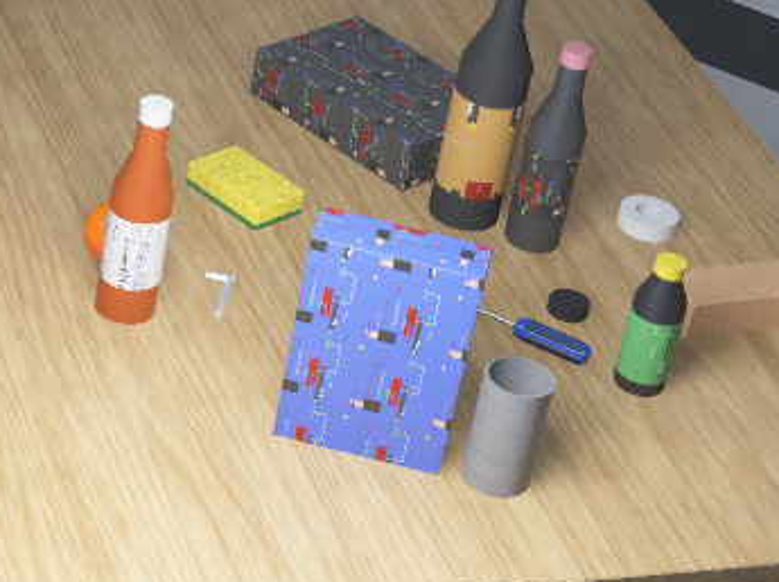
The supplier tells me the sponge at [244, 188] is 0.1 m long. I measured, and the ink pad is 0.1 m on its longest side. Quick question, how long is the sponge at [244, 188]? 0.1 m.
